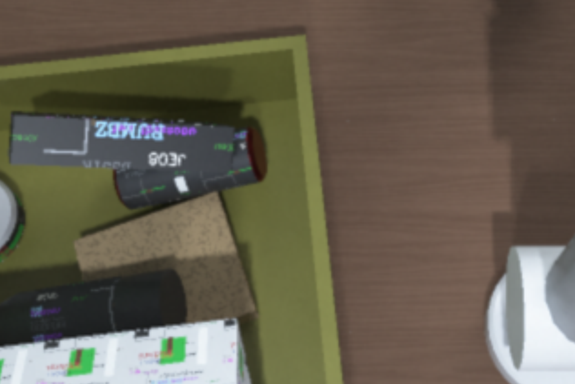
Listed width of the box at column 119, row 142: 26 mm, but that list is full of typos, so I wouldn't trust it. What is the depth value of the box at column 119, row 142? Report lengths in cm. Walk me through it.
Actual size ~ 4.0 cm
Edges: (120, 168), (122, 117)
Apparent size = sqrt((122 - 120)**2 + (168 - 117)**2) = 51 px
Focal length ~ 970 px
Depth = focal length * actual size / apparent size = 970 * 4.0 / 51 = 76.1 cm
